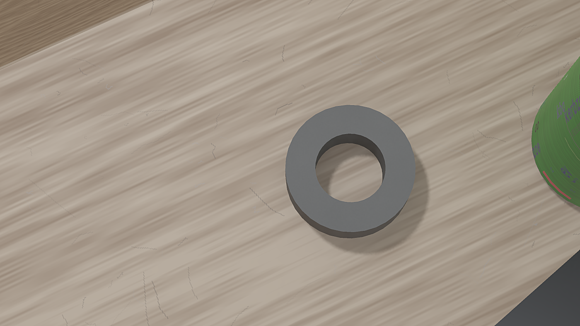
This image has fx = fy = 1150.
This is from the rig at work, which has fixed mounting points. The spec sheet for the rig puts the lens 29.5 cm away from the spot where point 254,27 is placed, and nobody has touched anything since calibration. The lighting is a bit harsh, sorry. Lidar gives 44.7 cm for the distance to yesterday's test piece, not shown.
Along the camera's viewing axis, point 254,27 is 29.5 cm out.
